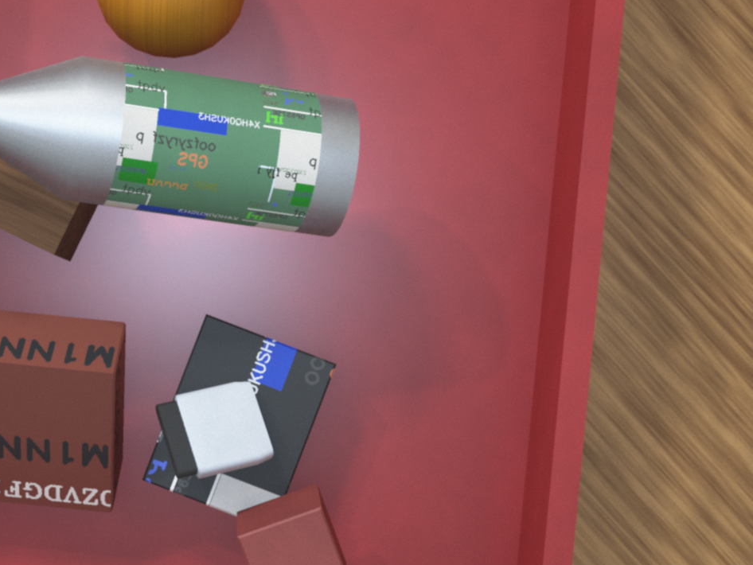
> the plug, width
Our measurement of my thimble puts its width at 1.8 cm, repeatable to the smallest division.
4 cm
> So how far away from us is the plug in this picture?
70.5 cm
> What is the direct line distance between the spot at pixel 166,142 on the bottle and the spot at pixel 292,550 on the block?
16.4 cm
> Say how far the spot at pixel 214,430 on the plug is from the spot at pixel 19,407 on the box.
7.7 cm
